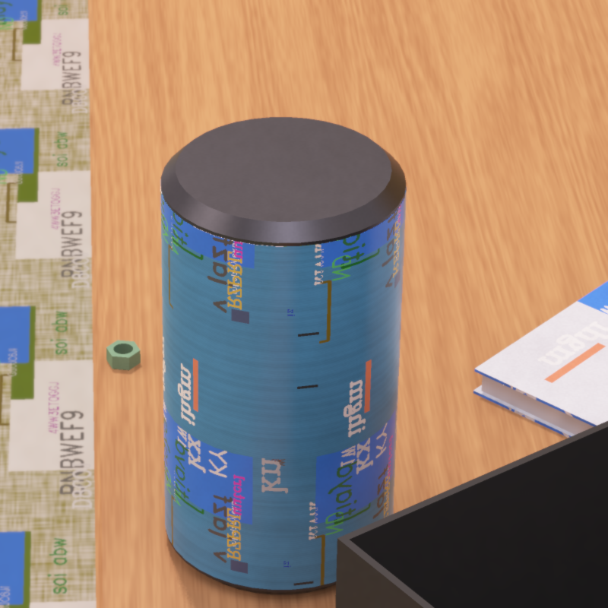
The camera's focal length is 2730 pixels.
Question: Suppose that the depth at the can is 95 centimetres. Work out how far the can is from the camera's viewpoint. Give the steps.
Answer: Depth = 95.0 cm (from the question)
There's nothing to calculate: the depth is 95.0 cm.
